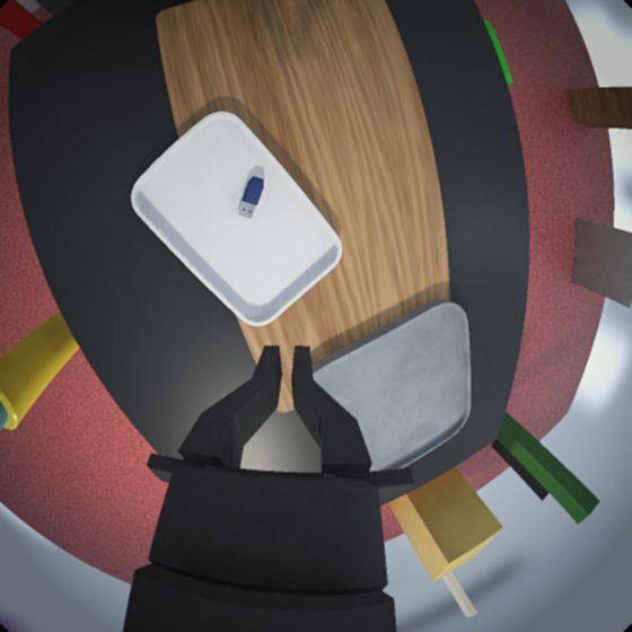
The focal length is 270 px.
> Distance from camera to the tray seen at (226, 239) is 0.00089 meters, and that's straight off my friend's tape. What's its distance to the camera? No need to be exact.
About 0.22 meters, going by the photo. Is 0.00089 meters a typo?
